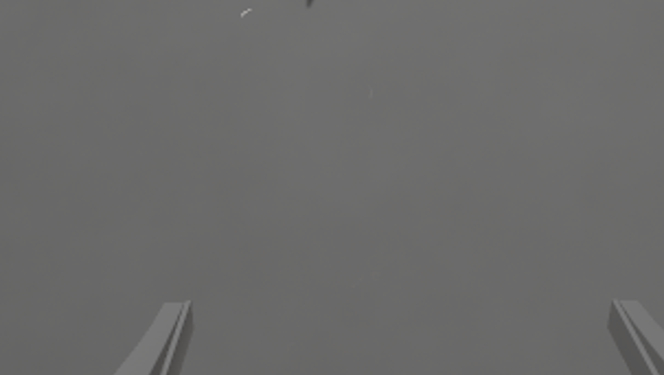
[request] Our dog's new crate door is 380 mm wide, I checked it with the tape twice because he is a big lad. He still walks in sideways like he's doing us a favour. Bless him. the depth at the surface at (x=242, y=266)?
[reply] 330 mm
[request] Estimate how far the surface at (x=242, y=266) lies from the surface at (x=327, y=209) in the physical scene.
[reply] 45 mm
